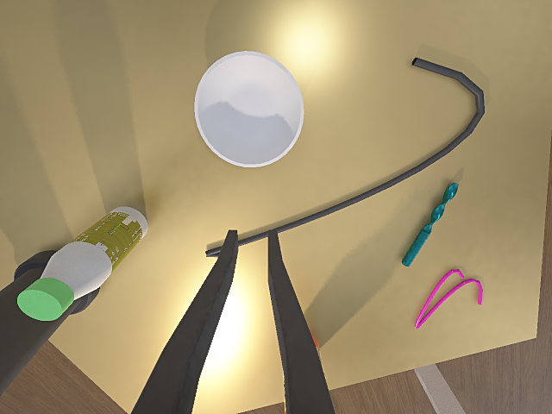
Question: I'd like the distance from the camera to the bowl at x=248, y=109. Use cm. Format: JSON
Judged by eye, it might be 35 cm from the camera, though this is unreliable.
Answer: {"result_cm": 24.9}

